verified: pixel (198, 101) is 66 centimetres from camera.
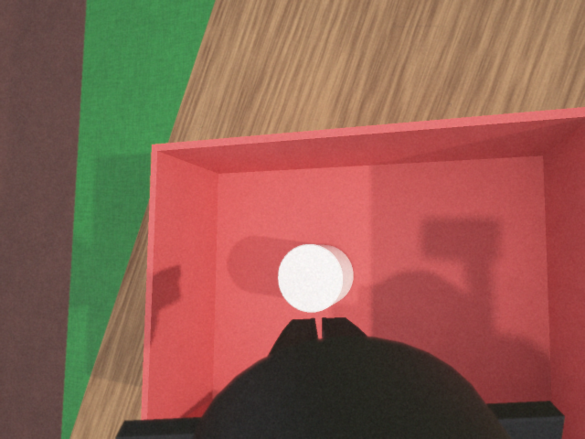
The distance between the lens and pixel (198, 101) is 66 centimetres.
